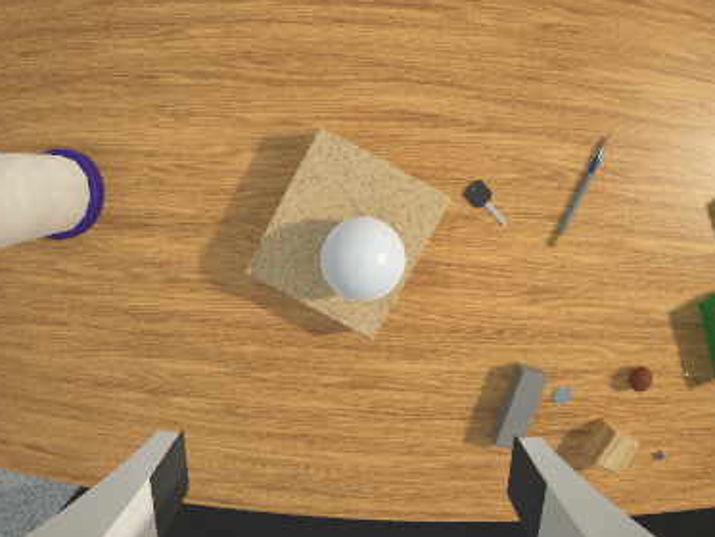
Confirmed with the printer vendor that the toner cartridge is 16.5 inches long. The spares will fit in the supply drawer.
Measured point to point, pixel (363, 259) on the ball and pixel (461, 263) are 5.8 inches apart.
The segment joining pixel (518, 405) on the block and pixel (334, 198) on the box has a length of 10.3 inches.
